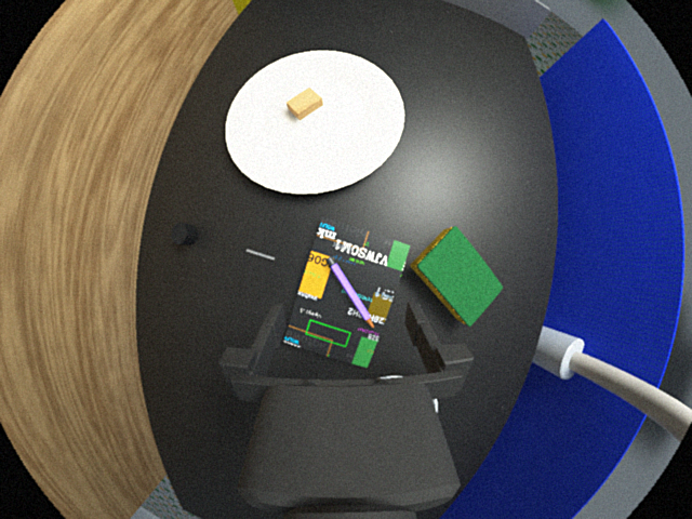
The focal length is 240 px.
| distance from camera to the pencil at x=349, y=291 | 11.4 inches |
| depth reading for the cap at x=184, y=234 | 11 inches |
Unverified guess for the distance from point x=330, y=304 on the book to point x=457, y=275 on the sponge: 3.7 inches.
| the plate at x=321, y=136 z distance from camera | 12 inches |
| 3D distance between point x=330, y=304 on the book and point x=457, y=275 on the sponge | 6.5 inches |
